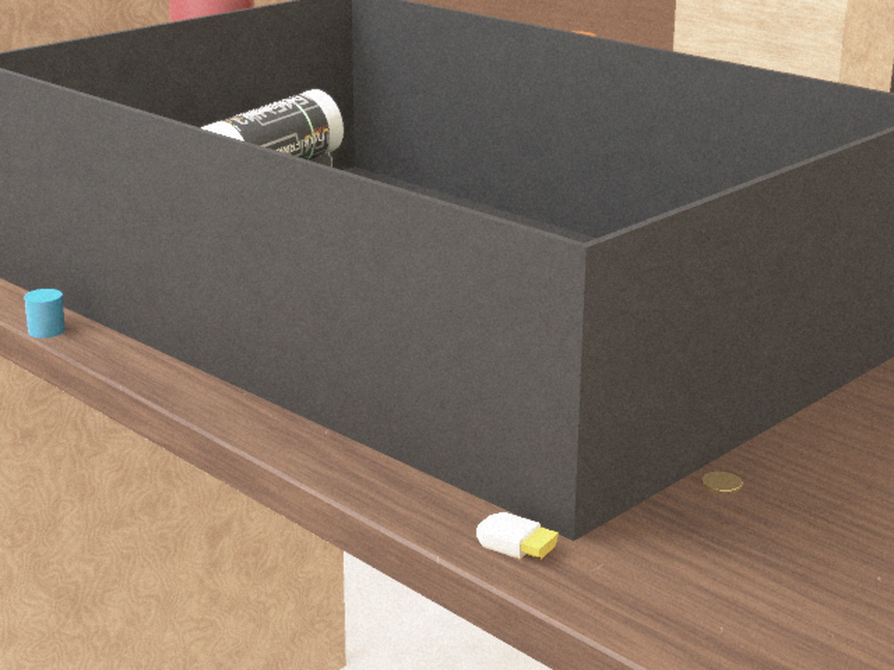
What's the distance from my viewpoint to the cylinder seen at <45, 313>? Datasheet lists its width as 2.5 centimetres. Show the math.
Physical size ≈ 2.5 cm, as given
Endpoints: (27, 315), (63, 311)
Apparent size = sqrt((63 - 27)^2 + (315 - 311)^2) = 36 px
Focal length ≈ 1550 px
Distance from the camera = focal length * physical size / apparent size = 1550 * 2.5 / 36 = 107.6 cm
